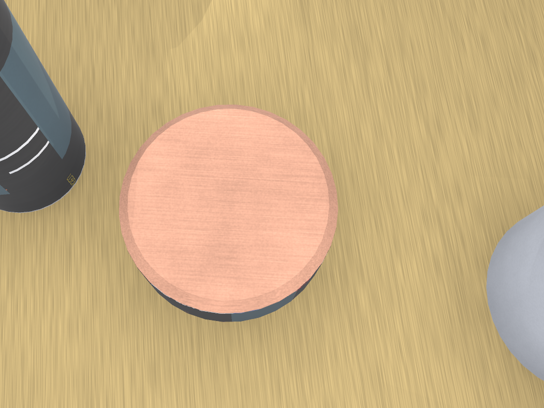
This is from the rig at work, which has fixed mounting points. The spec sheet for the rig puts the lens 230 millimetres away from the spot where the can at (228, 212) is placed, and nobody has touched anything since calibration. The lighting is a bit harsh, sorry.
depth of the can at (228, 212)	230 millimetres
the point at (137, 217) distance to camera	227 millimetres
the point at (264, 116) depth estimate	243 millimetres
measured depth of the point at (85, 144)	268 millimetres
